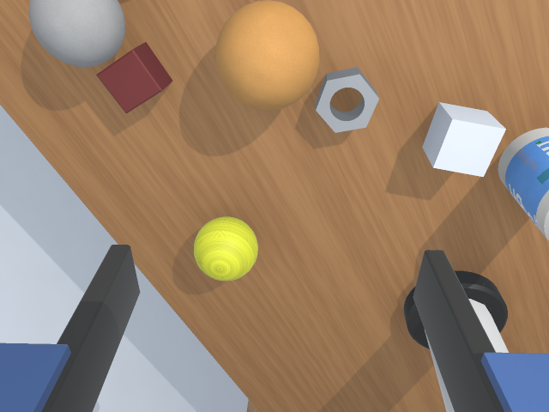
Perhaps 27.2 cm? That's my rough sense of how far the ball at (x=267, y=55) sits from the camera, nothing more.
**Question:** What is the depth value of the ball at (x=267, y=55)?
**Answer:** 24.3 cm

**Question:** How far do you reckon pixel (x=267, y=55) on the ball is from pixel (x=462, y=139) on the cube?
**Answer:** 14.5 cm

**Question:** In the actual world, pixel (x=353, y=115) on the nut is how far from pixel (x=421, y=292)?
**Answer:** 22.3 cm

